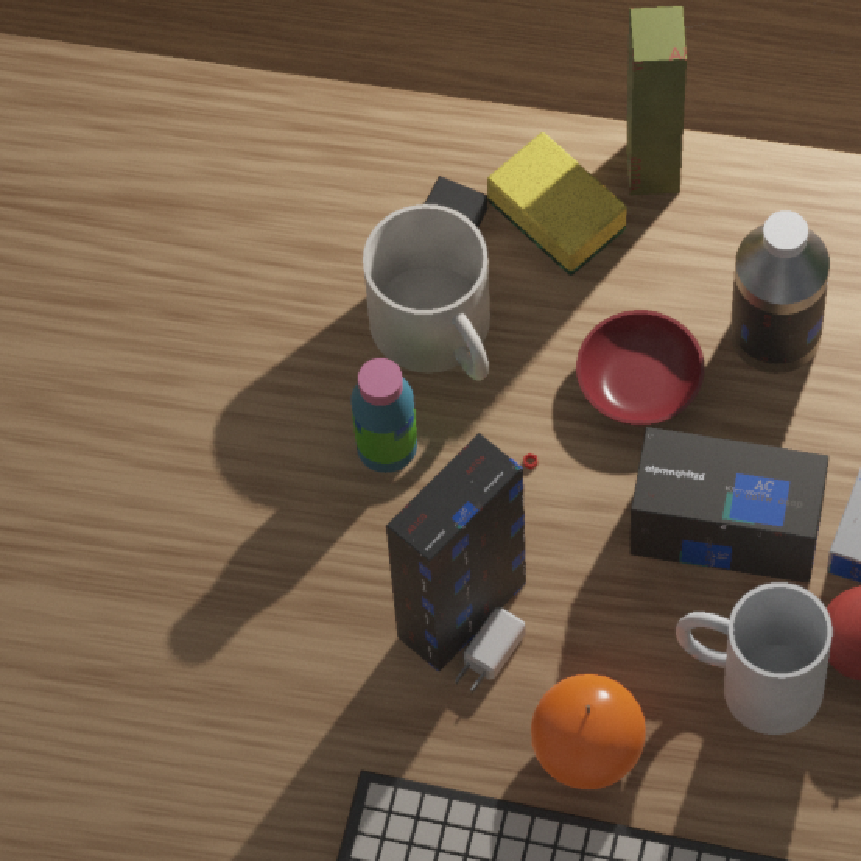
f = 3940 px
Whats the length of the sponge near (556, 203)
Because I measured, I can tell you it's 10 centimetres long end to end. 10 centimetres end to end.
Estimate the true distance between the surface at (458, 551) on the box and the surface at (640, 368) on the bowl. 31 centimetres
